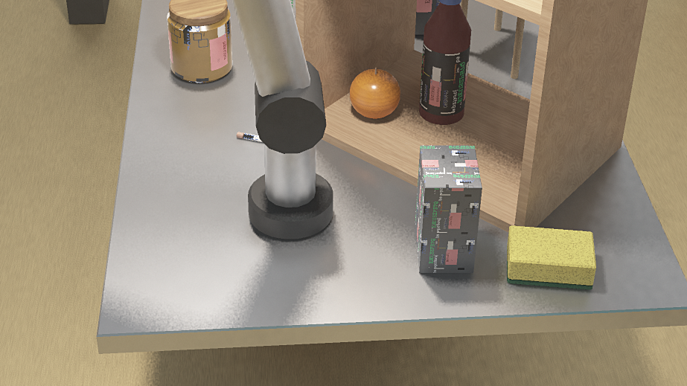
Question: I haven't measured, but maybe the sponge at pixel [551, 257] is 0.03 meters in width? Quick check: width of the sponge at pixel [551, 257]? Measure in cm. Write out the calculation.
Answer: Distance from the camera ≈ 138.0 cm
Edges: (549, 285), (553, 229)
Apparent size = √((553 − 549)² + (285 − 229)²) = 56 px
Focal length ≈ 1190 px
Actual size = distance from the camera × apparent size ÷ focal length = 138.0 × 56 ÷ 1190 = 6.5 cm
